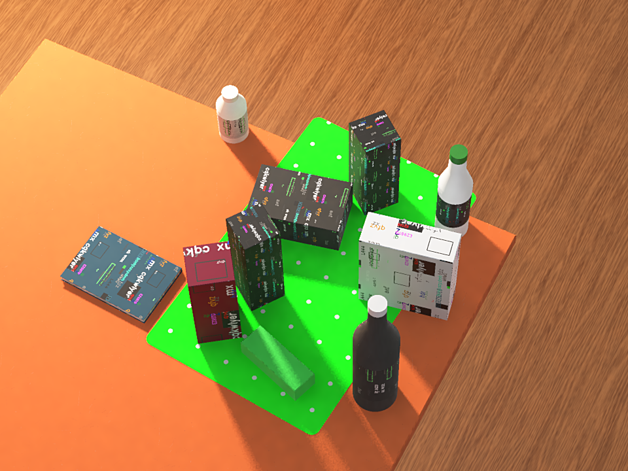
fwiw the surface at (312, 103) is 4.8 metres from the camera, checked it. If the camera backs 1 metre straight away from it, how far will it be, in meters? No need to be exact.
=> It works out to 5.8 metres.
